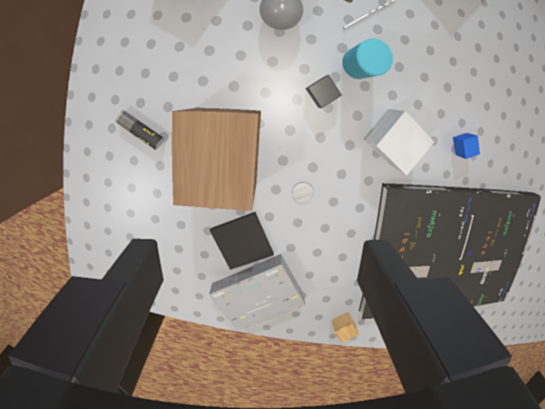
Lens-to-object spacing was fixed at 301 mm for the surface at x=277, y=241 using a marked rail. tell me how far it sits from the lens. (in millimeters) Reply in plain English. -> 301 mm, as you mentioned.
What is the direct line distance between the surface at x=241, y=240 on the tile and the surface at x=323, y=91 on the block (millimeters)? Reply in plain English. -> 162 mm
